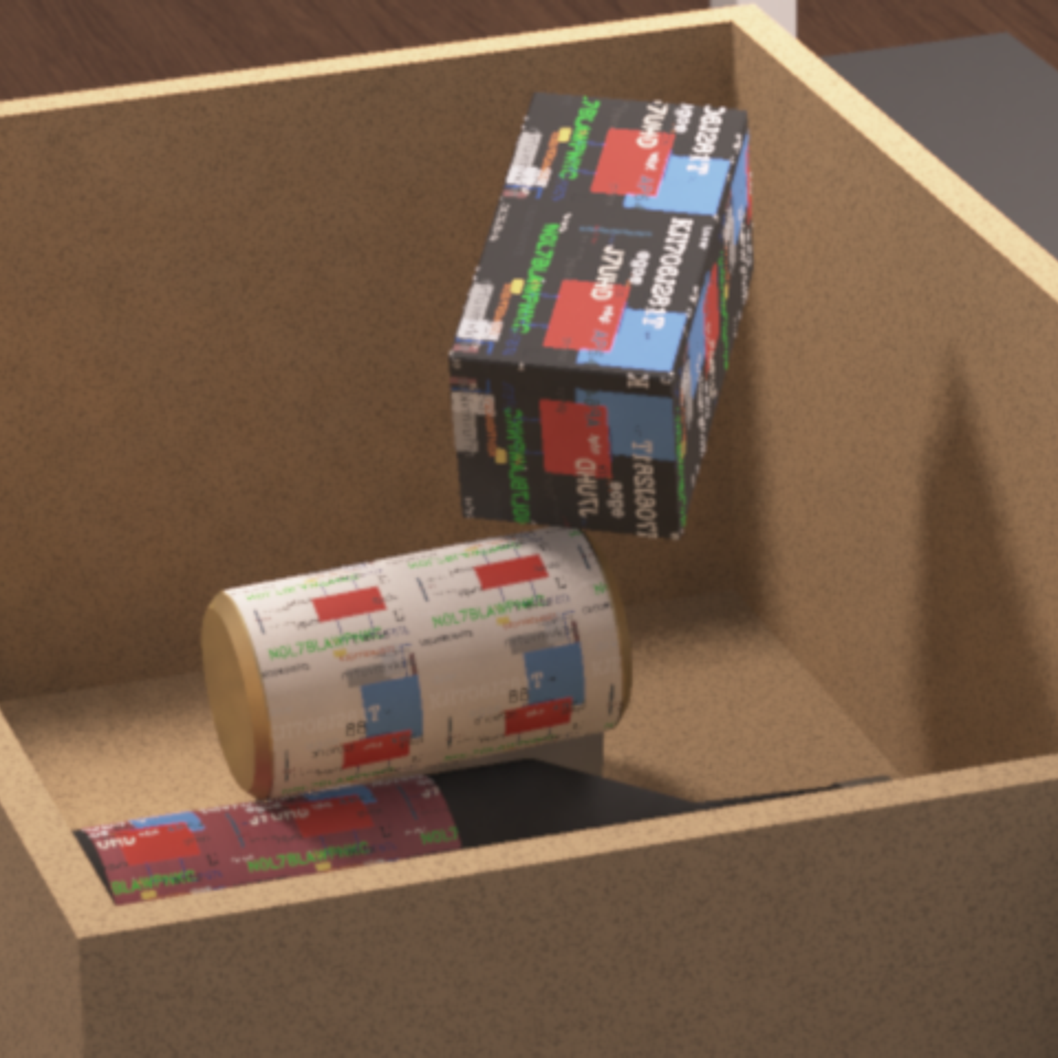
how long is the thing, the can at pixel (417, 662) roughly 0.4 feet
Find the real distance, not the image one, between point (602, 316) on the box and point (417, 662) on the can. roughly 0.4 feet
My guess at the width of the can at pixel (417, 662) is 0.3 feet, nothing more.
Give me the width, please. roughly 0.2 feet
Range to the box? roughly 5.9 feet
